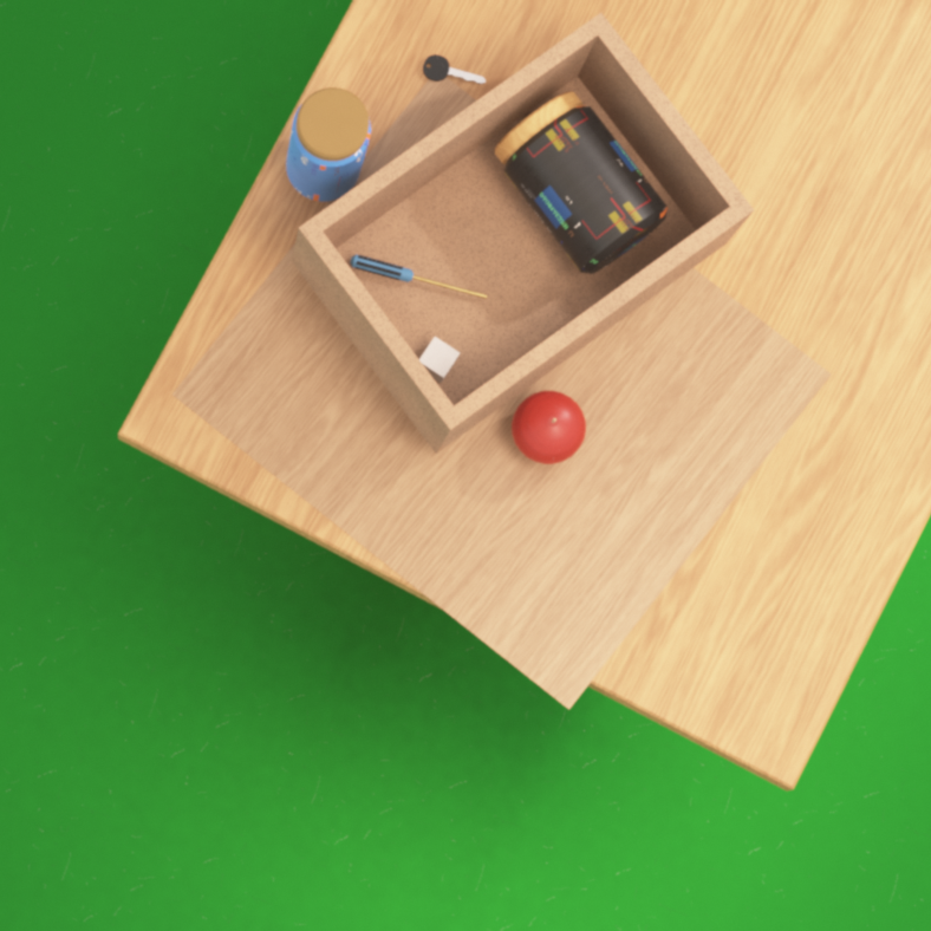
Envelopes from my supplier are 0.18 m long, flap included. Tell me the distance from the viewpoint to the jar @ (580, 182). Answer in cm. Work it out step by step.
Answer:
Actual span ≈ 13.4 cm
Edges: (528, 115), (630, 247)
Span in the image = √((630 - 528)² + (247 - 115)²) = 167 px
Focal length ≈ 2990 px
Depth = focal length · actual span / span in the image = 2990 · 13.4 / 167 = 239.9 cm
